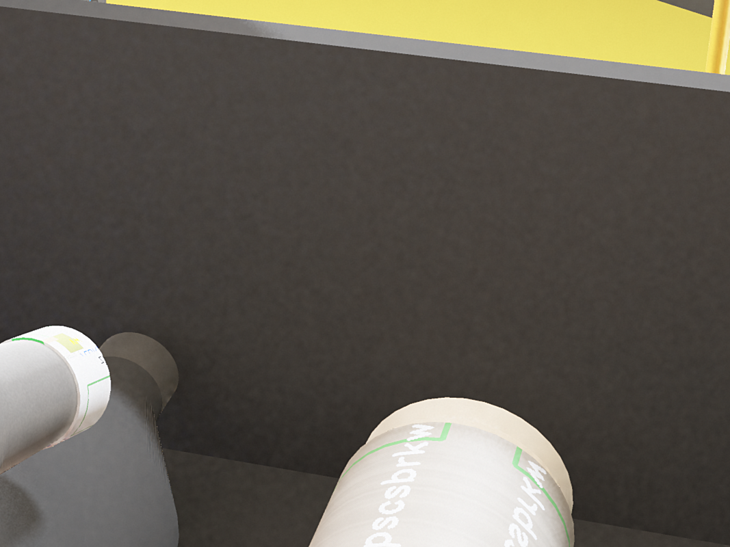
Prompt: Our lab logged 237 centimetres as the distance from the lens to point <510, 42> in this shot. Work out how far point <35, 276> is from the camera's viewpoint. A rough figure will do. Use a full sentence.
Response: The depth of point <35, 276> is 48 centimetres.

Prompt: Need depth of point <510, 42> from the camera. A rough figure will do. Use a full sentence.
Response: Measured from the camera, point <510, 42> is 237 centimetres away.

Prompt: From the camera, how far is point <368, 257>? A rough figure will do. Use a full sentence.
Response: Seen from the camera, point <368, 257> lies at a depth of 44 centimetres.

